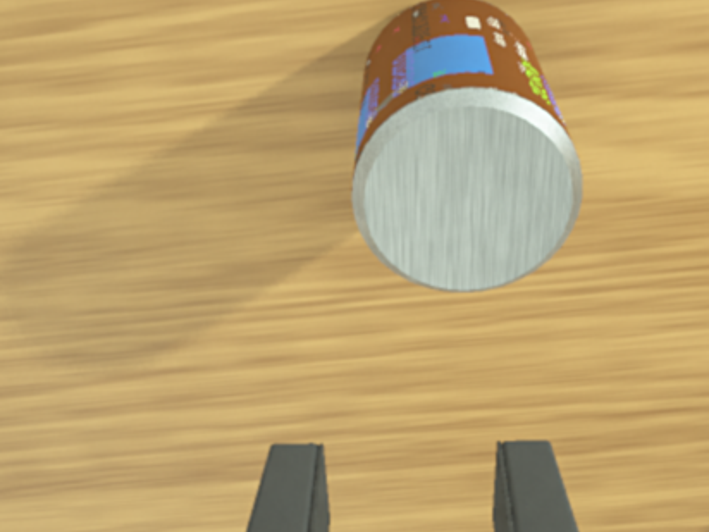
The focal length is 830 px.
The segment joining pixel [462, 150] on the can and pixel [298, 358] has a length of 216 mm.
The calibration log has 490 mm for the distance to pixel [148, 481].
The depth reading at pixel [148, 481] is 490 mm.
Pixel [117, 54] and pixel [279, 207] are 95 mm apart.
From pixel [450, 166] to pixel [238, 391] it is 238 mm.
